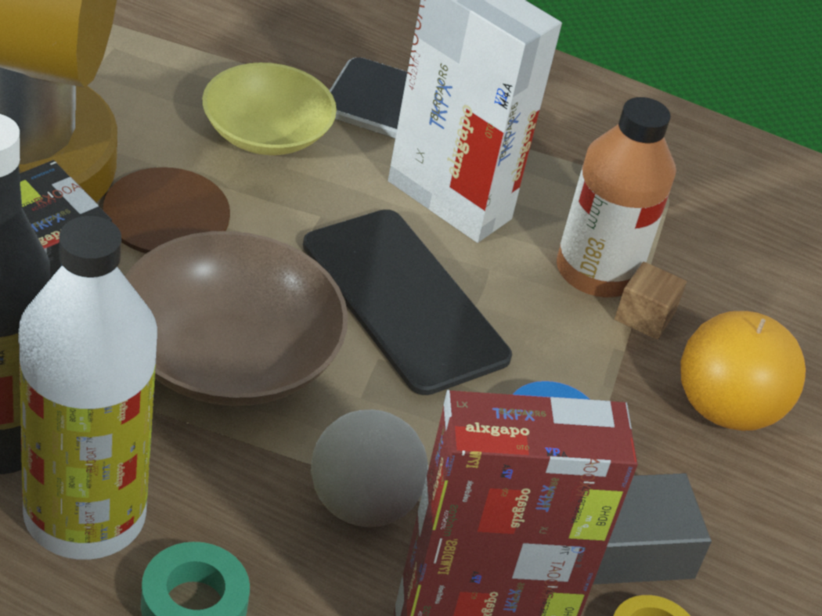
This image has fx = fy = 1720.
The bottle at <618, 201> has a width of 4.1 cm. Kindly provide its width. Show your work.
True size = 4.1 cm (given)
No estimate is needed, so the answer is 4.1 cm.
